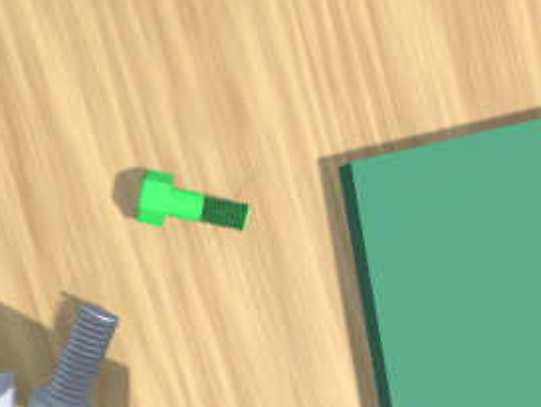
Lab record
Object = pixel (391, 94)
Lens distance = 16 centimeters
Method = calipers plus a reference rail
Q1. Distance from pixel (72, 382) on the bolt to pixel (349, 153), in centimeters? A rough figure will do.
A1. around 10 centimeters

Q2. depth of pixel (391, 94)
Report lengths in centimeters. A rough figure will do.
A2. 16 centimeters

